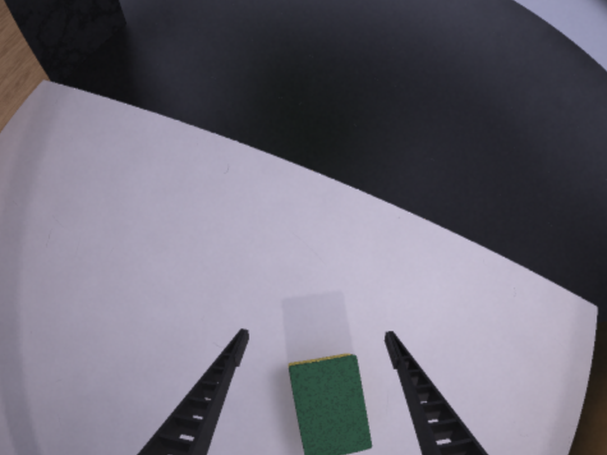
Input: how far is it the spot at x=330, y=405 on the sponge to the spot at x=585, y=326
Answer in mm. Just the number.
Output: 405
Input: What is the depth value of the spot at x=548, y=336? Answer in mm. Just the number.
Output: 277
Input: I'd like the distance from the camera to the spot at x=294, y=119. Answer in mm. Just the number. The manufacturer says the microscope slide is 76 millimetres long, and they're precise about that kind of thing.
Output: 1177
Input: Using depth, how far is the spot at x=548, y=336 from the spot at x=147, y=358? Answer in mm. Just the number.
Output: 478
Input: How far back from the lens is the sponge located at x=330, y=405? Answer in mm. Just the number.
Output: 218
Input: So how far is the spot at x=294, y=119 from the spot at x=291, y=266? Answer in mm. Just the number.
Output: 1009
